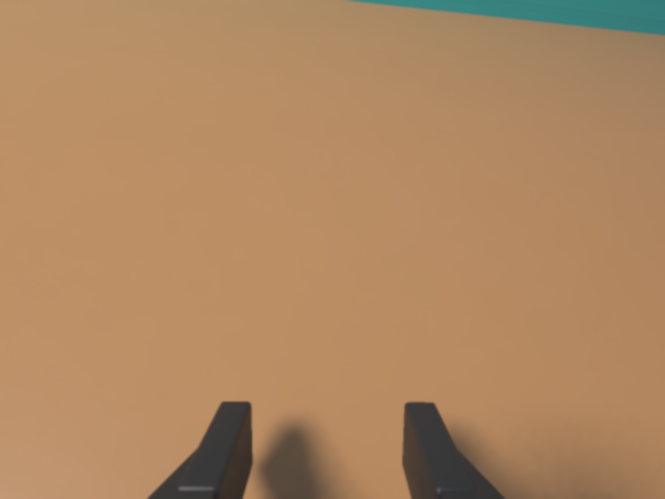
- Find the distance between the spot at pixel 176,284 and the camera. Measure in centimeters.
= 14.7
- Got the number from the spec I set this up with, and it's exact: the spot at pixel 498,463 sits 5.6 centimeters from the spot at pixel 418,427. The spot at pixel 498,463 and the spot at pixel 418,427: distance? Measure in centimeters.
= 5.6
